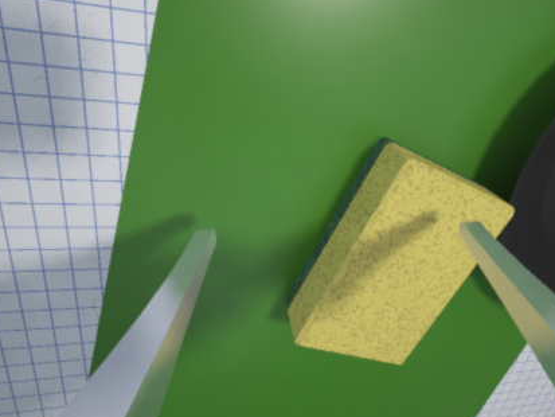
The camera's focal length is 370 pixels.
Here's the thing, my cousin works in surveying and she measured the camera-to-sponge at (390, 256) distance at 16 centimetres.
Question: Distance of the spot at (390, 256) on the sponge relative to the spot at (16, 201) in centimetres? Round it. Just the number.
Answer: 15

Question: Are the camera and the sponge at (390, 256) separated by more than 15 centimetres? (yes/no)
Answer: yes

